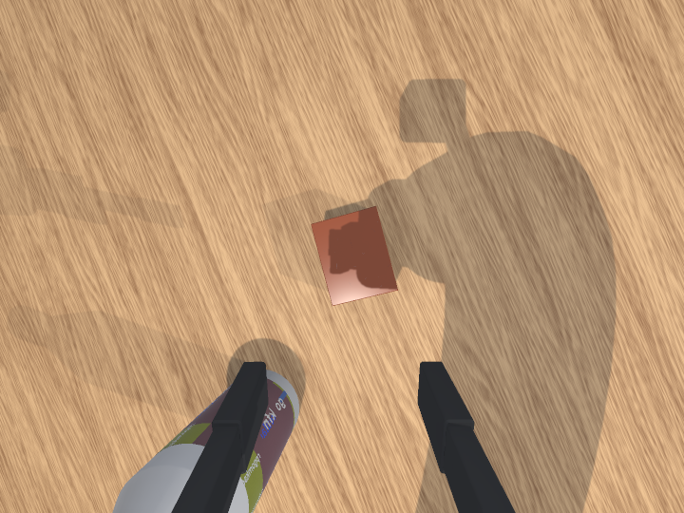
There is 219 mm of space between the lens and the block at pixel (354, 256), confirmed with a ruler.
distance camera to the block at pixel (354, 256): 219 mm.
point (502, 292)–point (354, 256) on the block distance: 125 mm.
